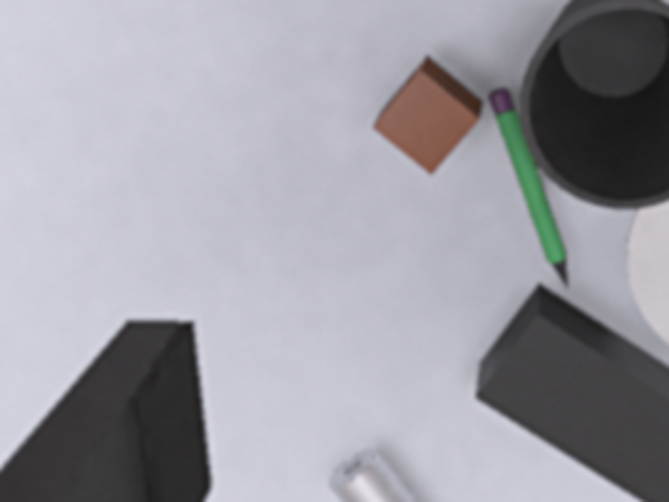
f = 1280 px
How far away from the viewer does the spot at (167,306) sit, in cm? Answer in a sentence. The camera sees the spot at (167,306) at a depth of 56.3 cm.
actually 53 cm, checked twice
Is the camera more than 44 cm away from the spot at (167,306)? Yes.
